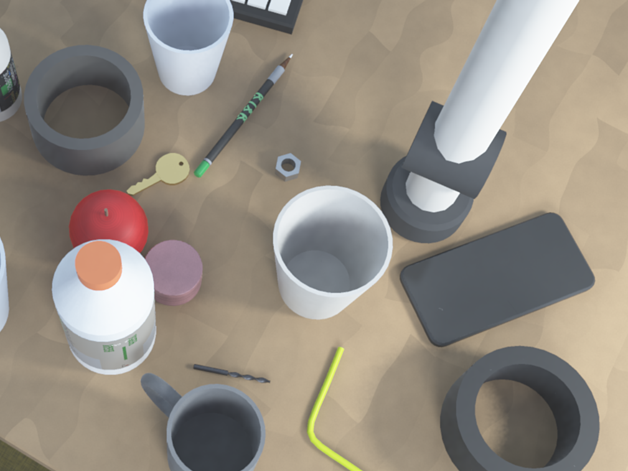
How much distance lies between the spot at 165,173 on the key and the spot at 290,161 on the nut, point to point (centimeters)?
Roughly 10.5 centimetres in a straight line.
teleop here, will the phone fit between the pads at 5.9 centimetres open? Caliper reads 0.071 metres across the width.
No.
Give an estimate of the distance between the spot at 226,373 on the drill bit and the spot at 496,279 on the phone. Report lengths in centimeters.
It comes to 23 centimetres.
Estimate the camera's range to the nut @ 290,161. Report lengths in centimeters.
Depth: 86.9 centimetres.
